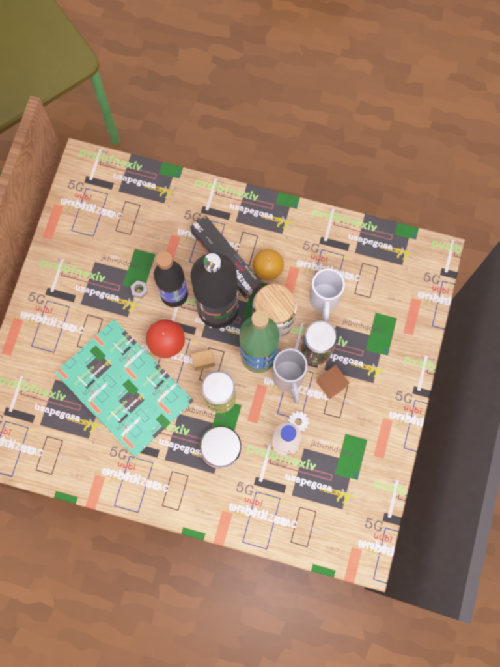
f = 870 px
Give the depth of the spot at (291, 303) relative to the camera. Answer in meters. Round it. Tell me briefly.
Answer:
The depth is 1.7 m.
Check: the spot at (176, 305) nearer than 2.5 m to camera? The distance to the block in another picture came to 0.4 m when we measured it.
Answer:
Yes
